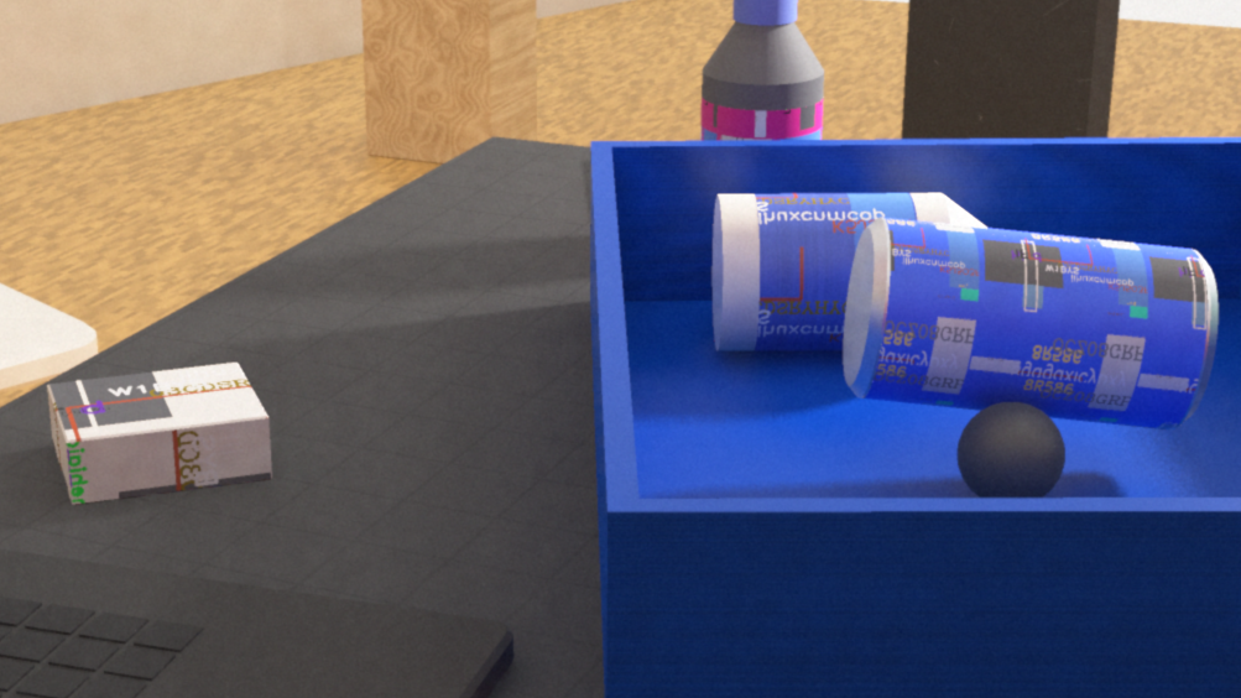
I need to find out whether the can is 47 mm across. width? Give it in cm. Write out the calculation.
Distance from the camera ≈ 79.3 cm
Opposite edges: (1023, 402), (1040, 233)
Span in pixels = √((1040 − 1023)² + (402 − 233)²) = 170 px
Focal length ≈ 2230 px
Actual span = distance from the camera × span in pixels / focal length = 79.3 × 170 / 2230 = 6.0 cm
